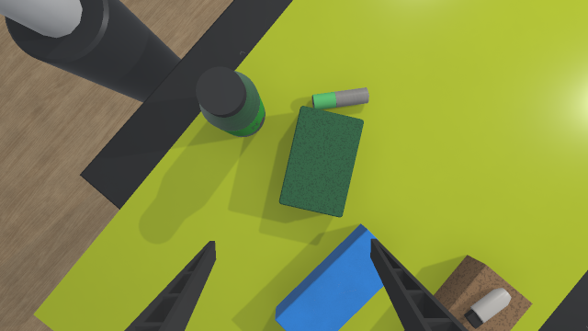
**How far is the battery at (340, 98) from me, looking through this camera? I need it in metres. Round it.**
0.31

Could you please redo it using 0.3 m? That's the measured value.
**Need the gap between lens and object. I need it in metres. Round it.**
0.3

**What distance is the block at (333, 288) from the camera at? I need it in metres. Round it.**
0.29

